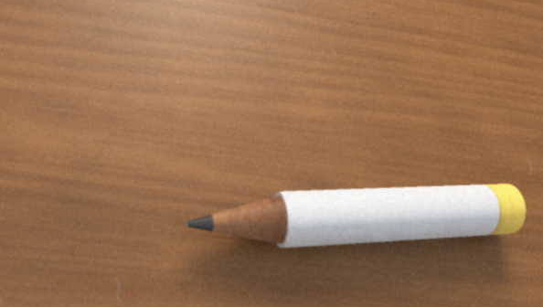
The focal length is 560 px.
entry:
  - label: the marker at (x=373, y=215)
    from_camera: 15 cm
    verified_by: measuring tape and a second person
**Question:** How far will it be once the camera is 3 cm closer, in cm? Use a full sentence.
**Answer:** It works out to 12 cm.

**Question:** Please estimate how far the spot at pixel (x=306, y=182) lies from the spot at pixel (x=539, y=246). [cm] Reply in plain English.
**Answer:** Straight-line distance, the spot at pixel (x=306, y=182) to the spot at pixel (x=539, y=246): 7.9 cm.

